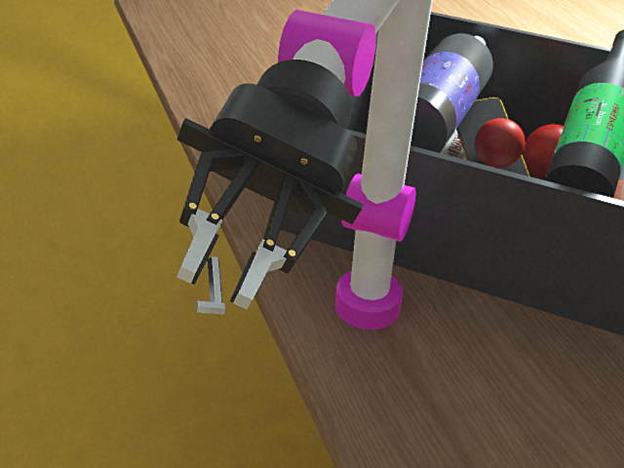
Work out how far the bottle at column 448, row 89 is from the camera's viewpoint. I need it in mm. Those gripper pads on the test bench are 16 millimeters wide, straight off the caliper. about 968 millimeters
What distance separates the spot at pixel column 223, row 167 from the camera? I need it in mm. about 532 millimeters
